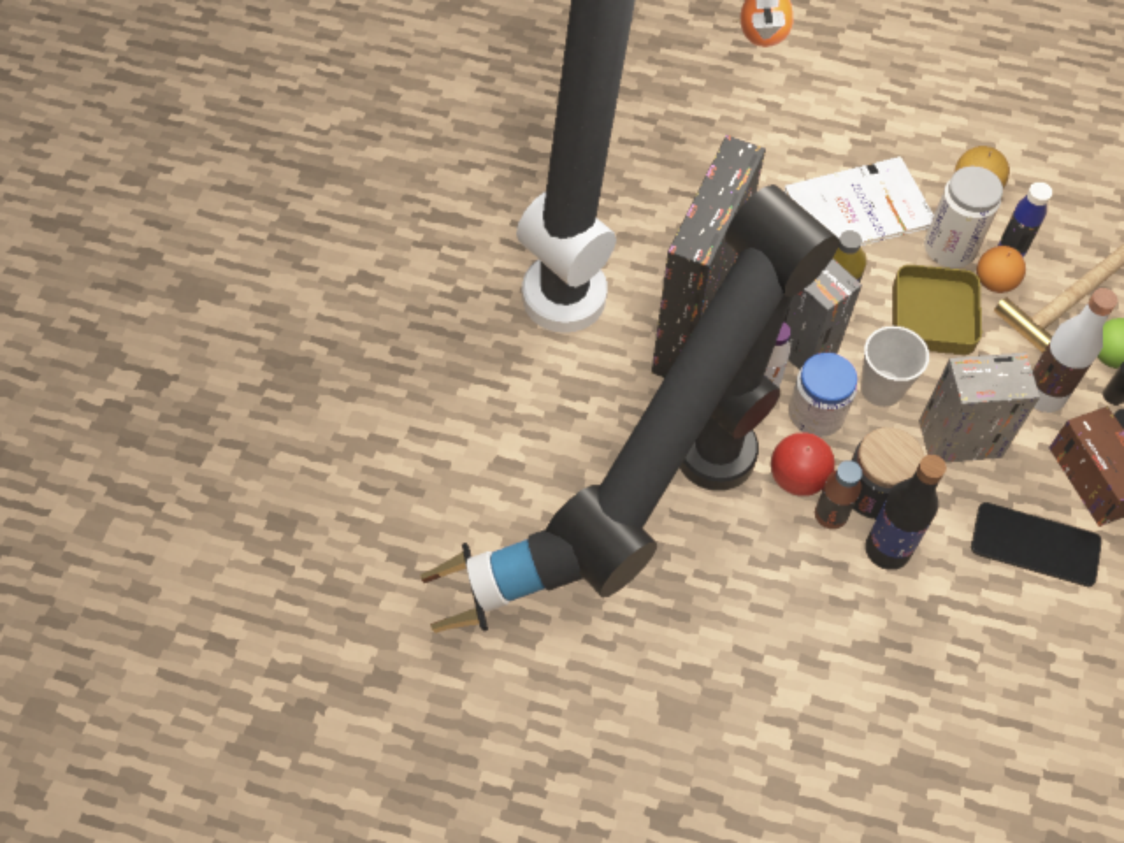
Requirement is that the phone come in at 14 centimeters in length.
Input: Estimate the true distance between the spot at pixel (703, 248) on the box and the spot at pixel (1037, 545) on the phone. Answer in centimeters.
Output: 58
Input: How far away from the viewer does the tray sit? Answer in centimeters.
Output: 196
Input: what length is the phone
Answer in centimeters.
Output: 16
